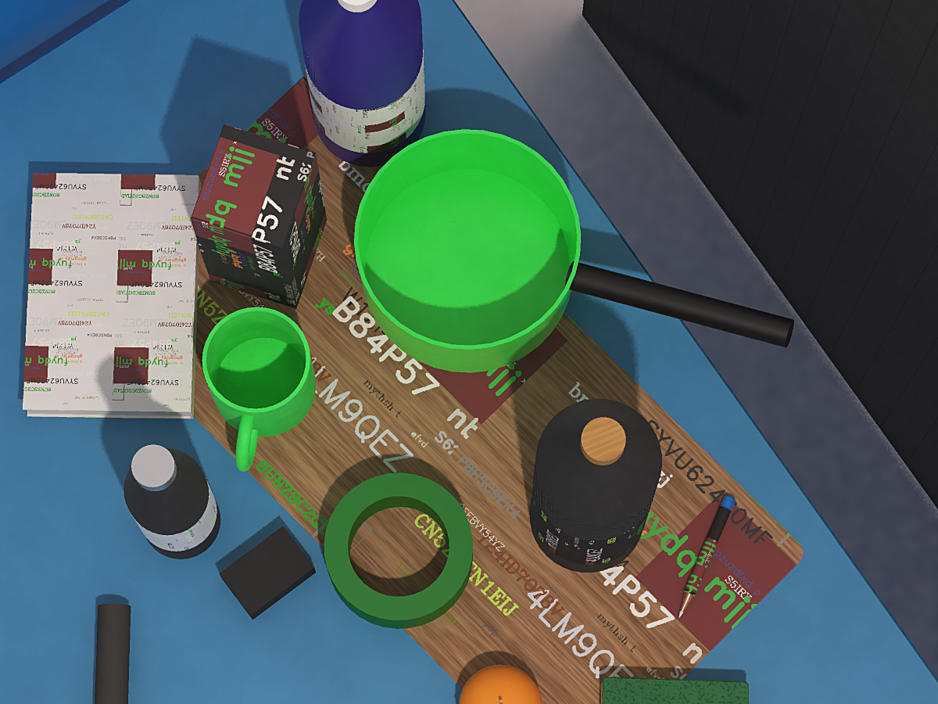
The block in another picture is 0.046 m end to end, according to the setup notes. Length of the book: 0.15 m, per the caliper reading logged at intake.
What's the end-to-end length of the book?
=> It's 0.15 m.
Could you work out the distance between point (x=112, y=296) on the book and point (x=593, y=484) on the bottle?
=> It comes to 0.37 m.
